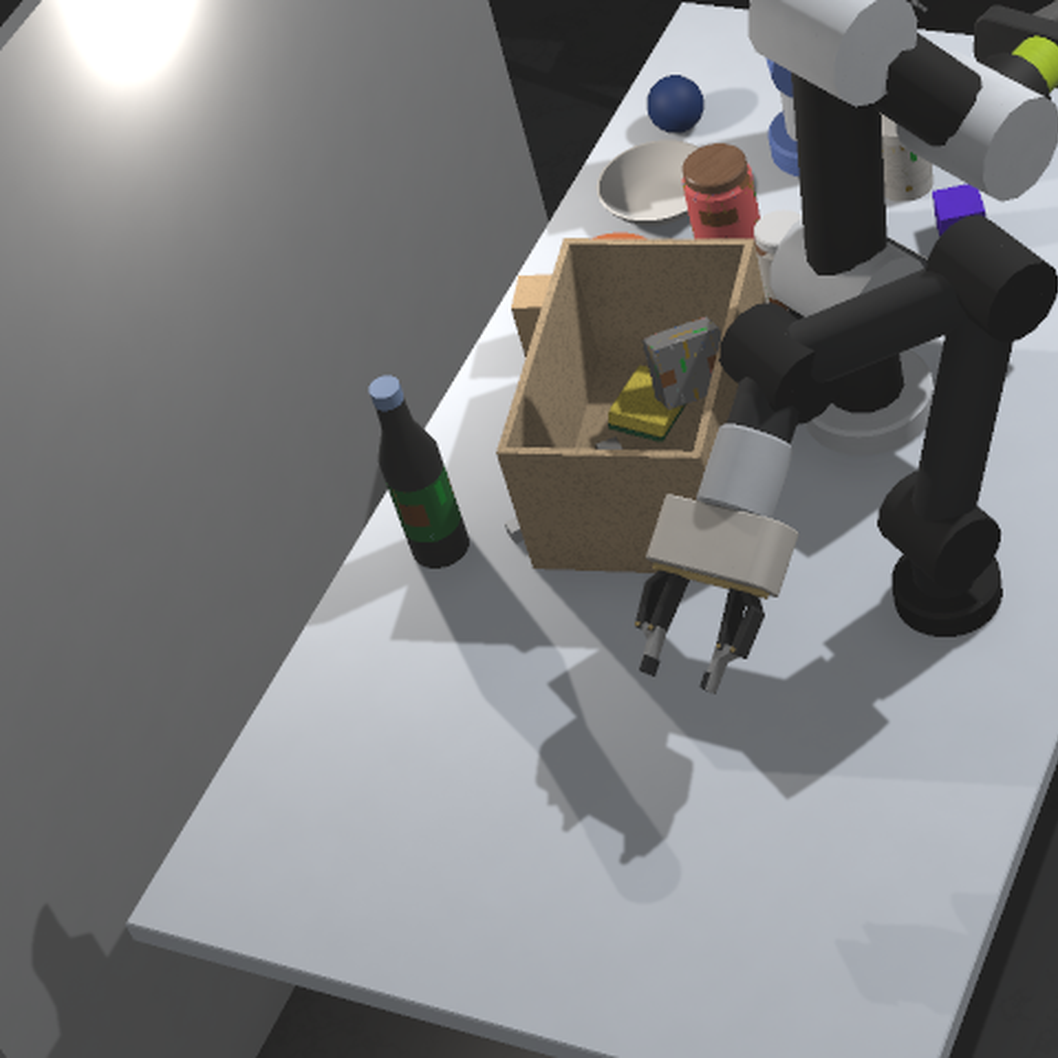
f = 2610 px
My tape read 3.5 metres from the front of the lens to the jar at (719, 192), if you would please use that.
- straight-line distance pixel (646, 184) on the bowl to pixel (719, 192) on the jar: 0.29 metres.
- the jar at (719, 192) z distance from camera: 3.5 metres.
